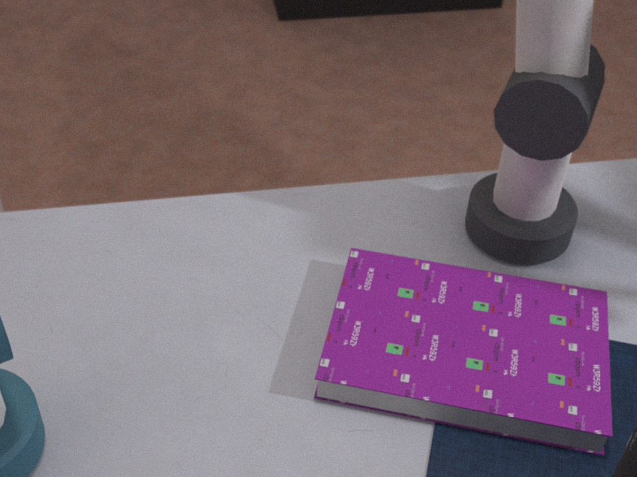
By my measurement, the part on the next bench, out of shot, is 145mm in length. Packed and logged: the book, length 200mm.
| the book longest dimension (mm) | 200 |
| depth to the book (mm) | 628 |
